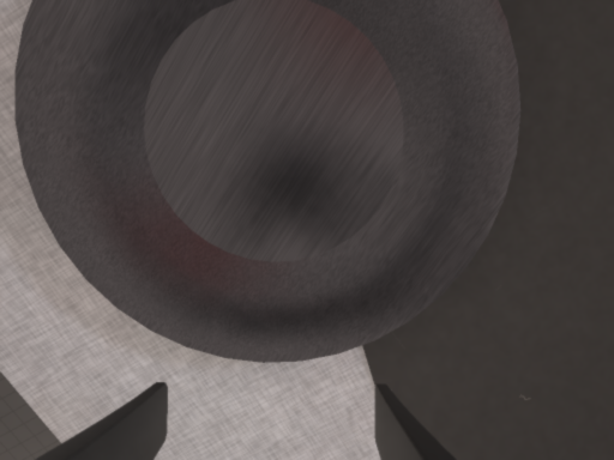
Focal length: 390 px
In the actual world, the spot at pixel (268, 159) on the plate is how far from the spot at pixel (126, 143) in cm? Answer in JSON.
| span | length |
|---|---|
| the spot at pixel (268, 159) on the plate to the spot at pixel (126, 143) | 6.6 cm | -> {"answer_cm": 6.6}
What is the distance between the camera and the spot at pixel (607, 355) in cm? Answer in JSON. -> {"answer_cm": 22.3}
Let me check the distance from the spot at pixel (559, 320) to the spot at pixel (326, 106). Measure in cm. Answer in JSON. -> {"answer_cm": 17.4}
